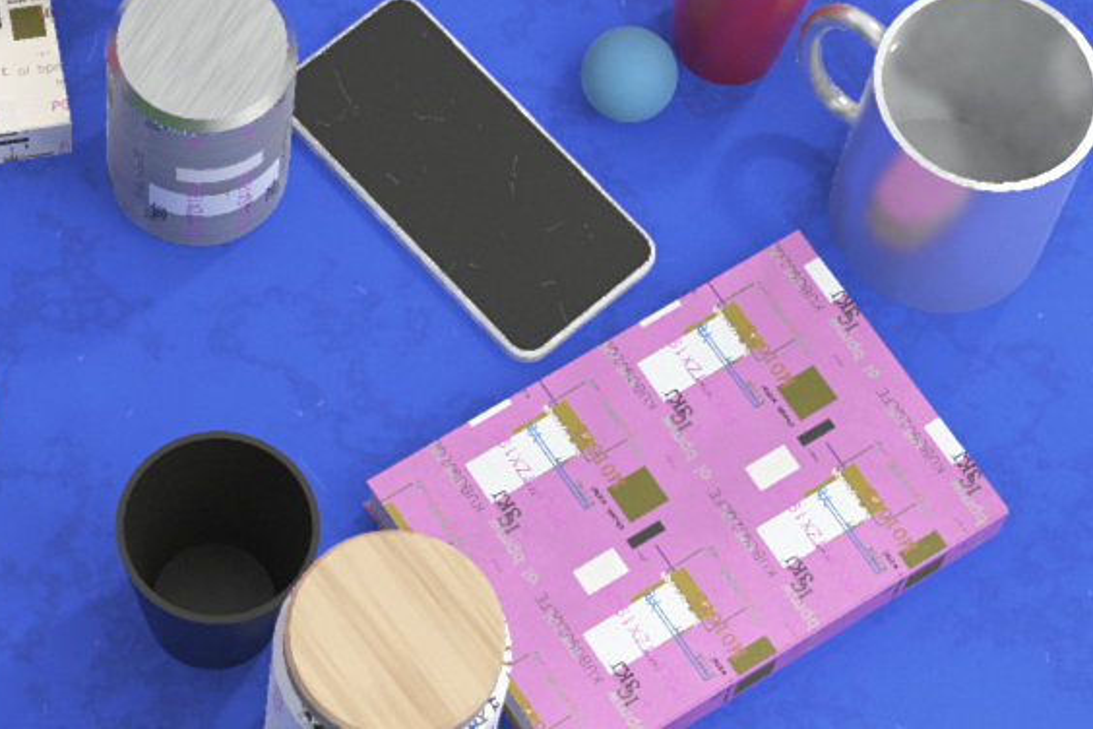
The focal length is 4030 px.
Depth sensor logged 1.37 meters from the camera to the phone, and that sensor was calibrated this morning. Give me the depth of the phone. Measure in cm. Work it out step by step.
Depth = 137.0 cm (as stated)
Answer: 137.0 cm
